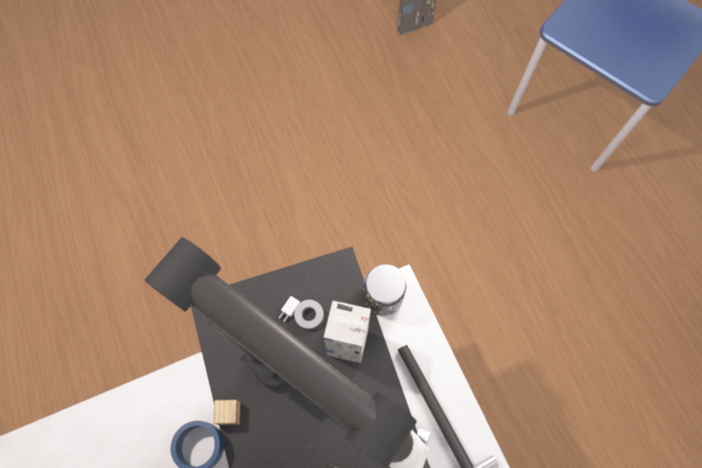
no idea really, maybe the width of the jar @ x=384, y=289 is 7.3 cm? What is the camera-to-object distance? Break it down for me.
True span ~ 8.5 cm
Endpoints: (363, 288), (405, 291)
Span in the image = sqrt((405 - 363)**2 + (291 - 288)**2) = 42 px
Focal length ~ 580 px
Depth = focal length * true span / span in the image = 580 * 8.5 / 42 = 117.4 cm
